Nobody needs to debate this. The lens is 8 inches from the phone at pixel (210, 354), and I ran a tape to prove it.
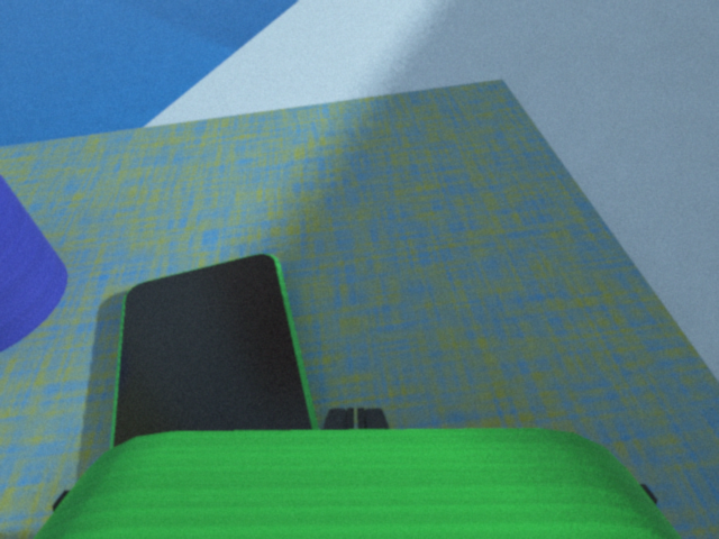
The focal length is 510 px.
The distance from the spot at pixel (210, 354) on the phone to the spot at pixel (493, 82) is 11 inches.
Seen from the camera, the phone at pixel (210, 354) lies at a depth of 8 inches.
